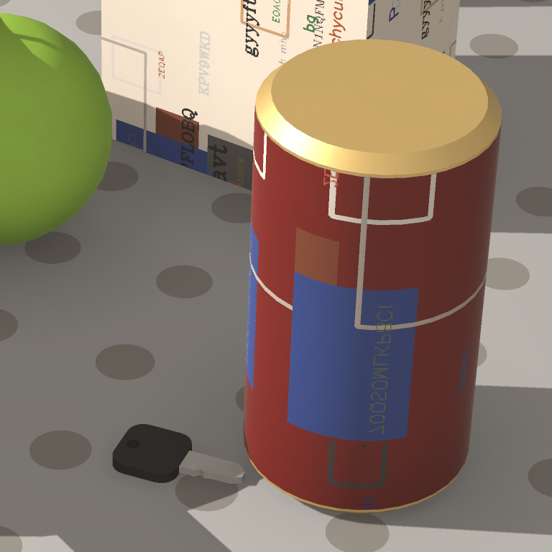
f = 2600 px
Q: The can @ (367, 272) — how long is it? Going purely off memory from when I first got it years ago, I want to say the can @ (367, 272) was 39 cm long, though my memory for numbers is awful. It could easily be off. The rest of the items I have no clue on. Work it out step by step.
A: Depth ≈ 72.3 cm
Opposite edges: (363, 513), (380, 39)
Span in pixels = √((380 - 363)² + (513 - 39)²) = 474 px
True span = depth × span in pixels / focal length = 72.3 × 474 / 2600 = 13.2 cm
